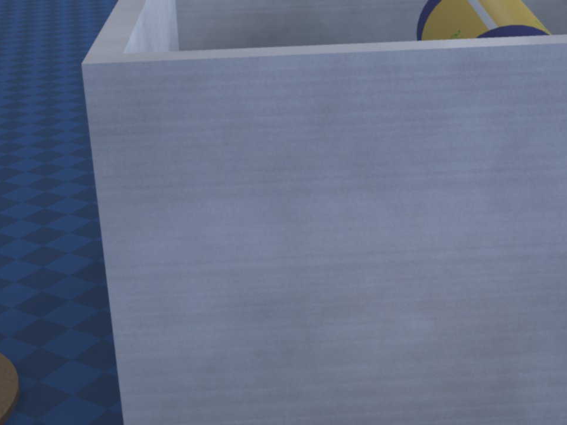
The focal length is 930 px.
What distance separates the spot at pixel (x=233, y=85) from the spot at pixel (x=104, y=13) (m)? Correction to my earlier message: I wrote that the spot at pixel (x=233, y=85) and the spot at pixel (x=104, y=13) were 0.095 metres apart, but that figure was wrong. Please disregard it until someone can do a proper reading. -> 1.011 metres
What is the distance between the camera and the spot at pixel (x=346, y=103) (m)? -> 0.287 metres
